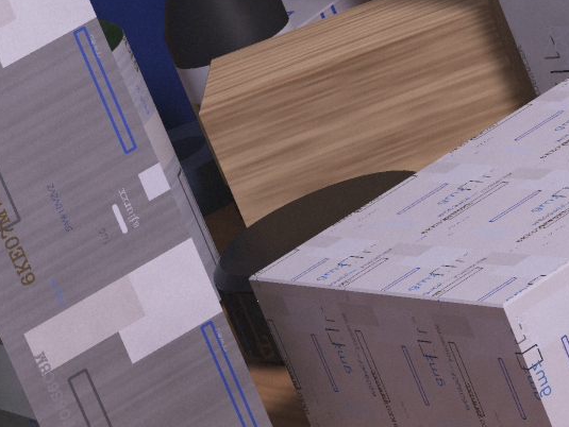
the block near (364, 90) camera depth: 1.62m
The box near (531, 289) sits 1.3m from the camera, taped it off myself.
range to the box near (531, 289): 1.3m
